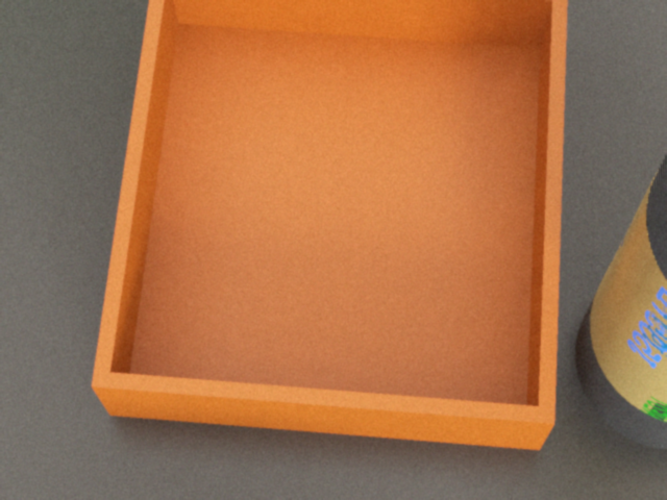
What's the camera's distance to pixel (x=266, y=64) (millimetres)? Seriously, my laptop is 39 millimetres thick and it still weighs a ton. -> 631 millimetres
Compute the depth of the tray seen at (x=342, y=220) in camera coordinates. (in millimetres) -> 604 millimetres
